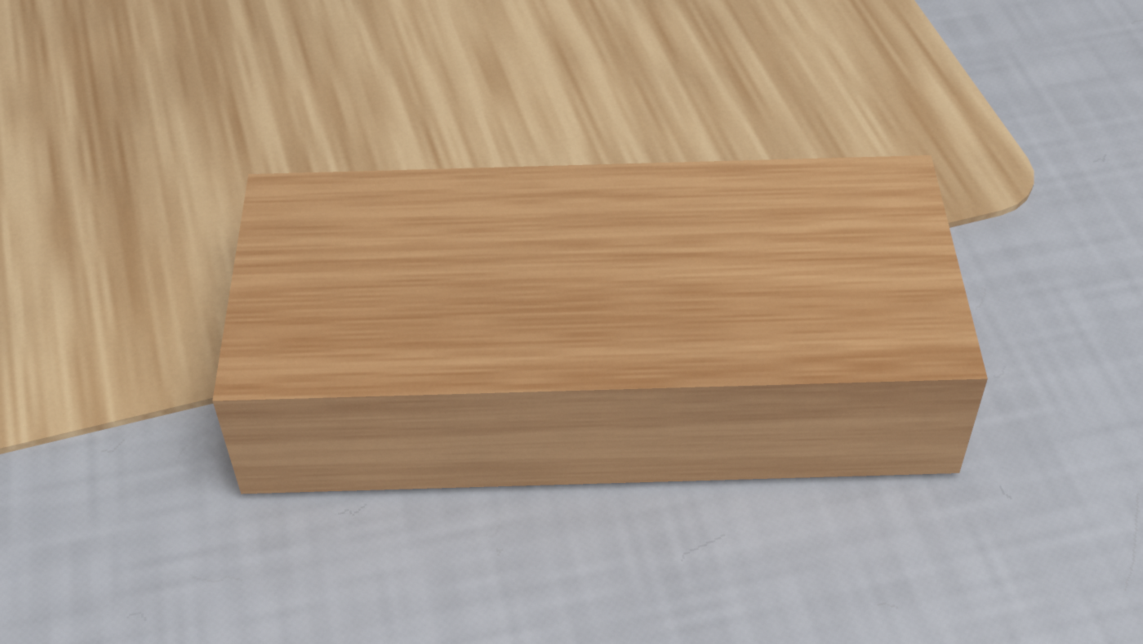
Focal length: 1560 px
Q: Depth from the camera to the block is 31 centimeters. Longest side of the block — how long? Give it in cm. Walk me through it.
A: Distance from the camera = 31.0 cm (given)
Edges: (223, 334), (971, 313)
Size in the image = sqrt((971 - 223)^2 + (334 - 313)^2) = 748 px
Physical size = distance from the camera * size in the image / focal length = 31.0 * 748 / 1560 = 14.9 cm
